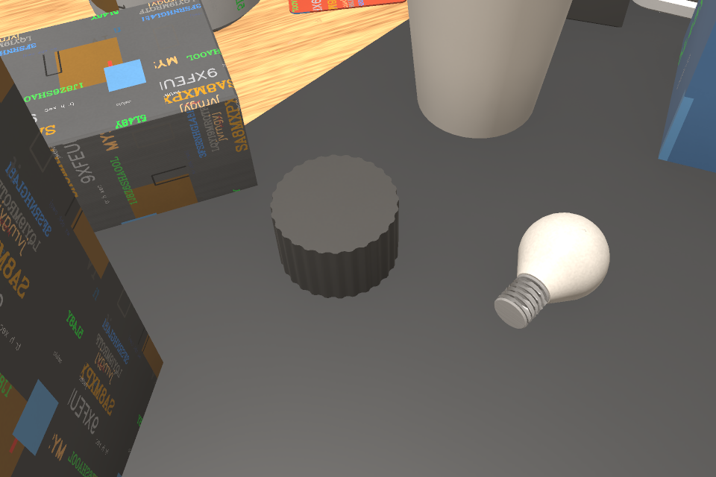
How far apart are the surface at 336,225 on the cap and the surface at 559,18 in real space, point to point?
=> about 10 cm
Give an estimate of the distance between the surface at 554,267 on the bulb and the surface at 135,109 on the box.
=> about 13.7 cm
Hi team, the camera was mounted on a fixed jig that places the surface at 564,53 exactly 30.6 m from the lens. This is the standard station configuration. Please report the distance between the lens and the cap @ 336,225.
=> about 22.4 cm
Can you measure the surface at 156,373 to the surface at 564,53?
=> about 20.6 cm
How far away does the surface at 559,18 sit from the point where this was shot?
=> about 23.9 cm
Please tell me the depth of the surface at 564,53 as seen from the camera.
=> Roughly 30.6 cm. The 30.6 m figure must have the wrong number or unit.
